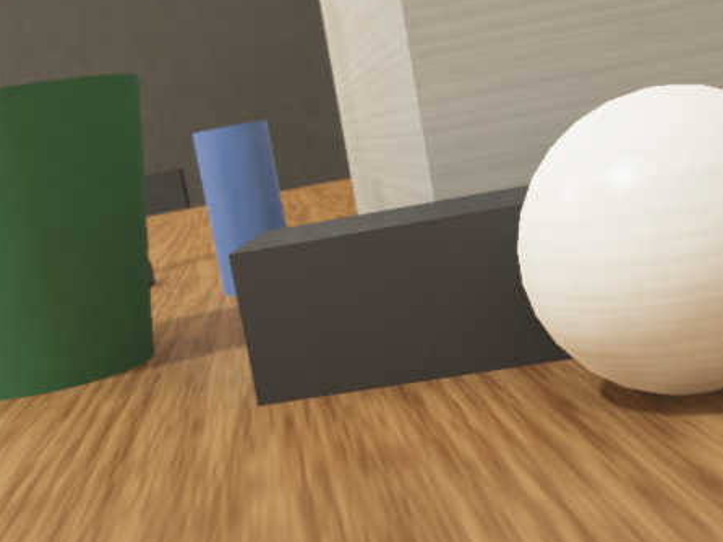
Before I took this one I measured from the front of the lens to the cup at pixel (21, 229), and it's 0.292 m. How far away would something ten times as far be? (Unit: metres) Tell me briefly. That would be 2.92 m.
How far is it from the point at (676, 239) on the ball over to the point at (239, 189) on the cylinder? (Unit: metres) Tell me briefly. I get 0.279 m.
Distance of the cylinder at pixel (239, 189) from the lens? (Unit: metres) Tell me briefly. 0.431 m.
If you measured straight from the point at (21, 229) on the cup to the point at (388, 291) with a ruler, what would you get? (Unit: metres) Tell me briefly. 0.111 m
